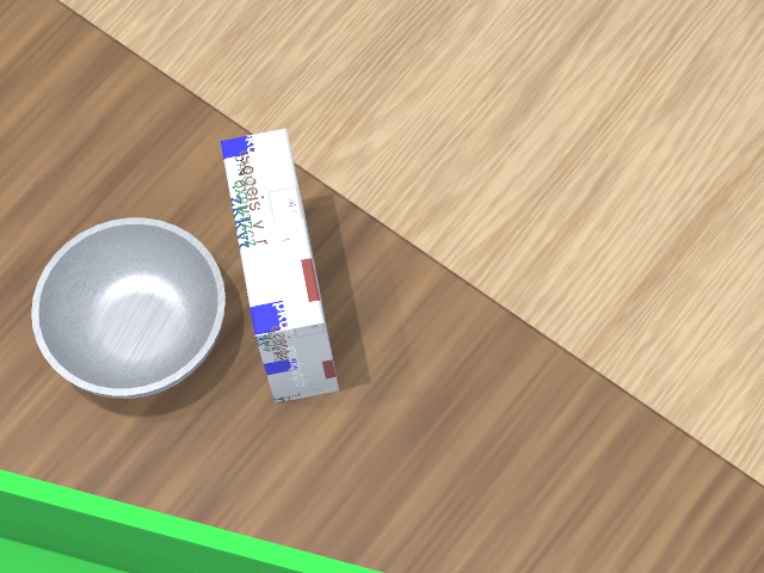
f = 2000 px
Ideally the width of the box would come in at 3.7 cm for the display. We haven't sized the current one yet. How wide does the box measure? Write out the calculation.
Depth ≈ 77.8 cm
Opposite edges: (244, 272), (313, 259)
Span in the image = sqrt((313 - 244)^2 + (272 - 259)^2) = 70 px
True span = depth * span in the image / focal length = 77.8 * 70 / 2000 = 2.7 cm
